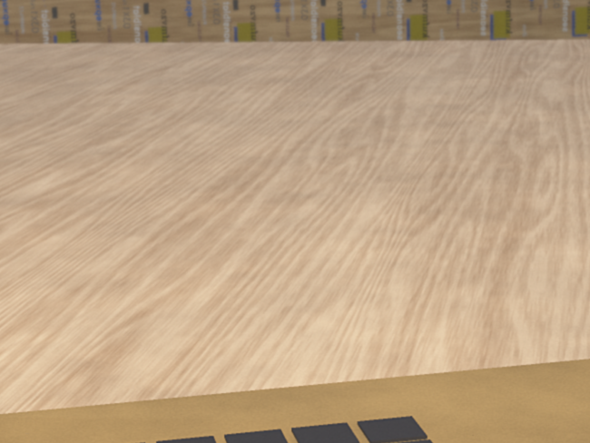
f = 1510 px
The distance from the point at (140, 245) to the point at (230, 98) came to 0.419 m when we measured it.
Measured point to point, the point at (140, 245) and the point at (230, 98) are 0.419 m apart.
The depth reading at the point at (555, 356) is 0.471 m.
